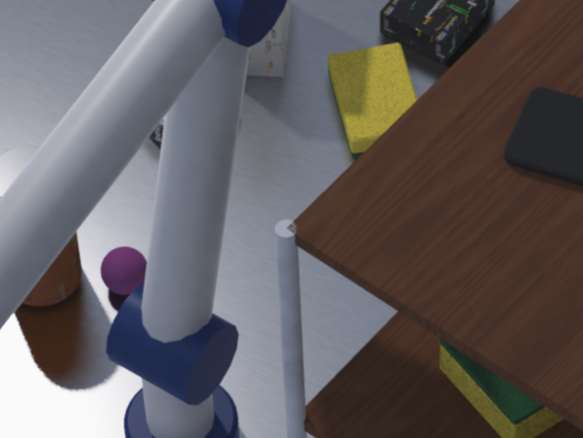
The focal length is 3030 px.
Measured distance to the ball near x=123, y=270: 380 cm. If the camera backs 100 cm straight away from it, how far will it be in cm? 480 cm
